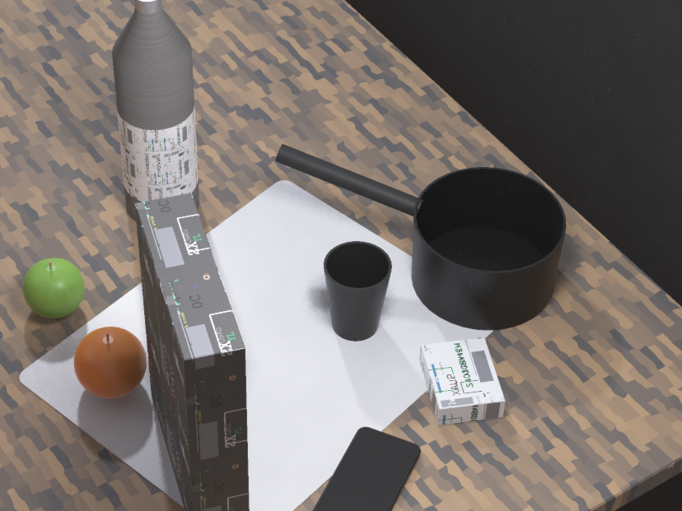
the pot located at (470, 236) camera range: 6.6 feet.
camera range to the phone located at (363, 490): 5.8 feet.
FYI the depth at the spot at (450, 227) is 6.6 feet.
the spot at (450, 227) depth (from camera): 6.6 feet.
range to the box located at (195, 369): 4.9 feet.
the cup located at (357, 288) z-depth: 6 feet.
